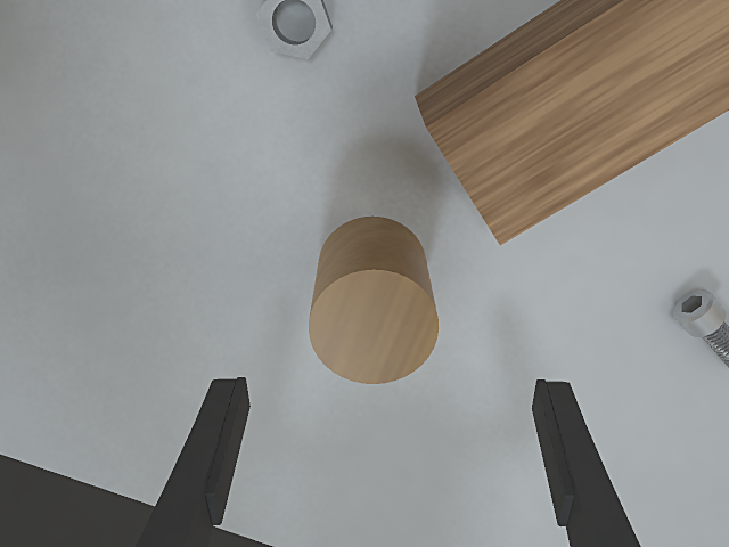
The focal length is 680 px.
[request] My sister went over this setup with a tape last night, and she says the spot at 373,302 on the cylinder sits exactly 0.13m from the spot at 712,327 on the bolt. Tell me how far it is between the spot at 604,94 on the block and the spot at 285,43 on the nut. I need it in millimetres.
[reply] 95
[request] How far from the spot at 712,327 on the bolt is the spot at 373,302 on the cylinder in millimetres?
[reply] 130
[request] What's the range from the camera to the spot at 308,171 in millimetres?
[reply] 234
